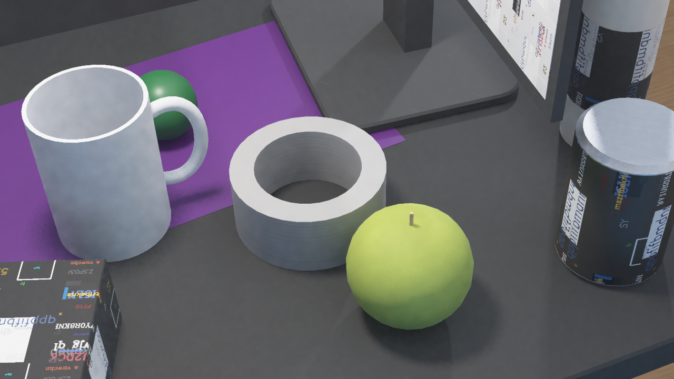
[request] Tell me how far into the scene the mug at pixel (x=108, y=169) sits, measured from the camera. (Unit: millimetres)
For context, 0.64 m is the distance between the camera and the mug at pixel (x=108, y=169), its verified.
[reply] 640 mm
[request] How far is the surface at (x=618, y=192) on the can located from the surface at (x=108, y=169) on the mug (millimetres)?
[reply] approximately 324 mm
